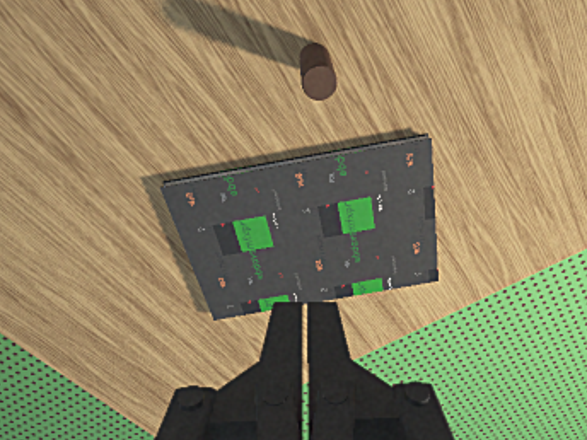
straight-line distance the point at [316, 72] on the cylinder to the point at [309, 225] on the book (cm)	16.1
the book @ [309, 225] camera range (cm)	43.6
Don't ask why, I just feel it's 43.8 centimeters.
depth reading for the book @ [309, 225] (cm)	43.6
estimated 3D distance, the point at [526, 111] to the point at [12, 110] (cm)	41
